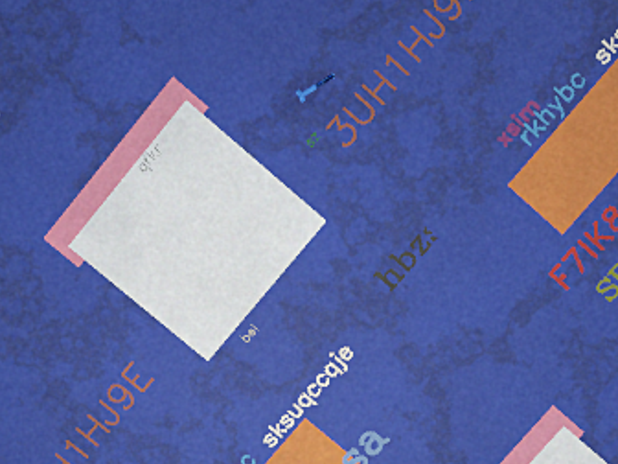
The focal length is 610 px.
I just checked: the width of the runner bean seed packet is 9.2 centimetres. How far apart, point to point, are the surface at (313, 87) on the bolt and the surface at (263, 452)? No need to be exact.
It comes to 22 centimetres.

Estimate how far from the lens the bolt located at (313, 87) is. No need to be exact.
It's about 37 centimetres away.

